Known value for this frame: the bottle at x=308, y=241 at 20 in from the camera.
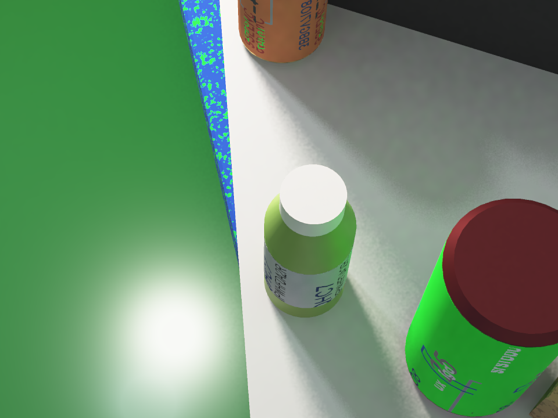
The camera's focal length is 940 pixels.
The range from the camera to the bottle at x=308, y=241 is 20 in.
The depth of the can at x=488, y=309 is 17.5 in.
